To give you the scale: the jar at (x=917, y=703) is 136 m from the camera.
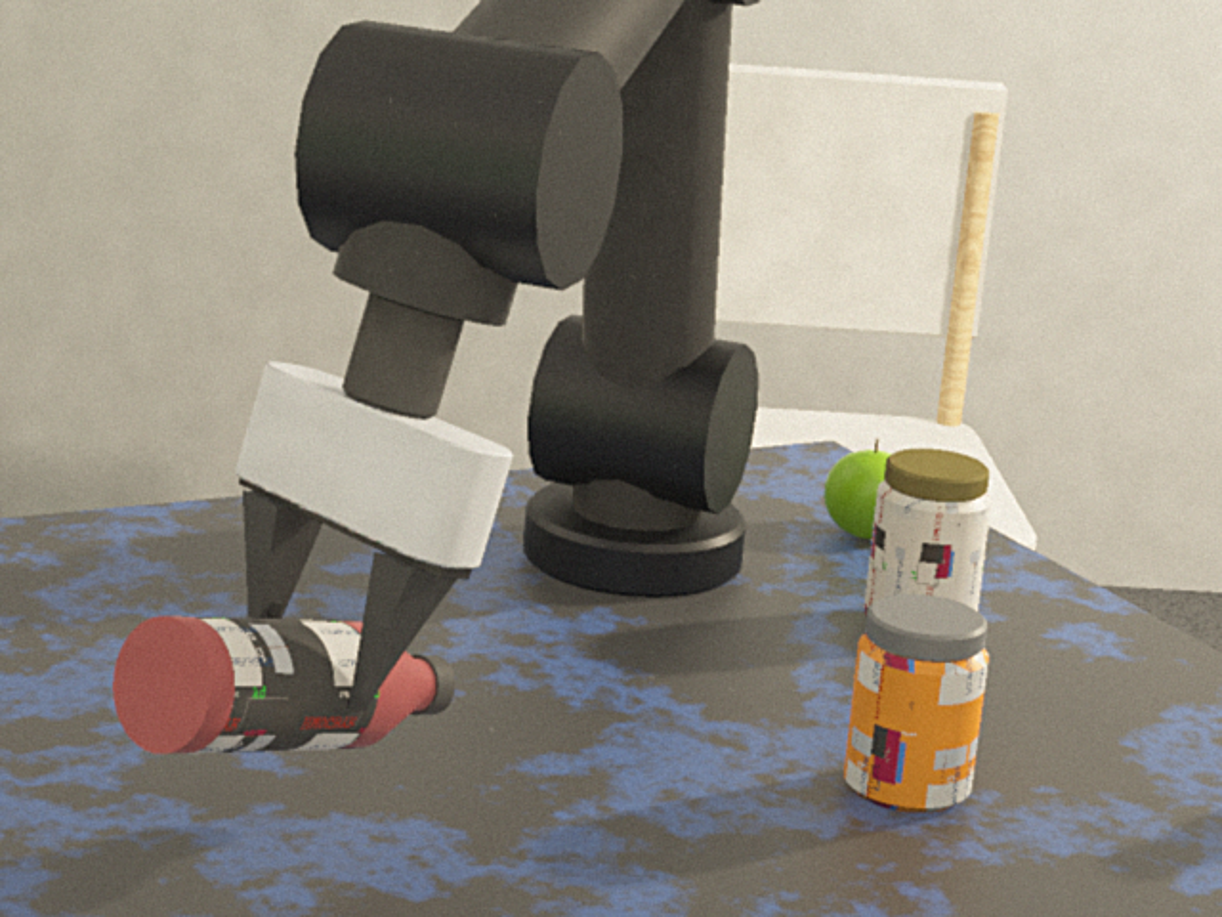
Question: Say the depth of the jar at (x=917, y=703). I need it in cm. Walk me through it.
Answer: 136 m can't be right, so I'll go by the picture.
Actual span ≈ 11.2 cm
Edge pixels: (902, 811), (930, 597)
Span in the image = √((930 − 902)² + (811 − 597)²) = 216 px
Focal length ≈ 2630 px
Distance = focal length × actual span ÷ span in the image = 2630 × 11.2 ÷ 216 = 136.4 cm
